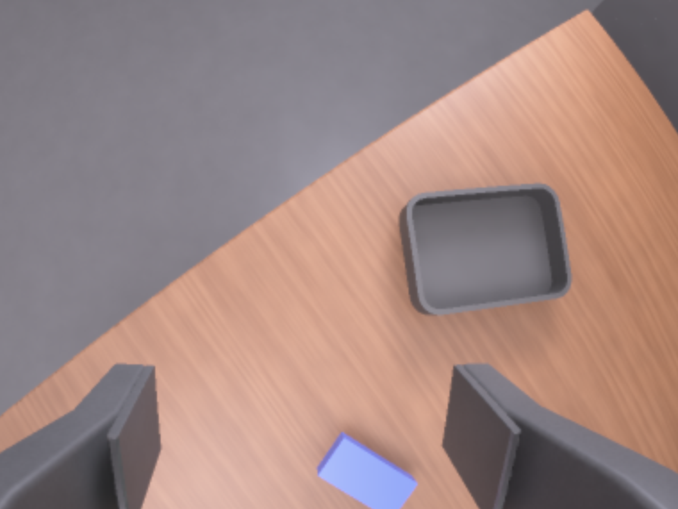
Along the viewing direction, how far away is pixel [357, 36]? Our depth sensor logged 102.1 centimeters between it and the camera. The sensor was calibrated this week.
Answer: 102.1 centimeters
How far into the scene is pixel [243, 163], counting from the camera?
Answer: 97 centimeters
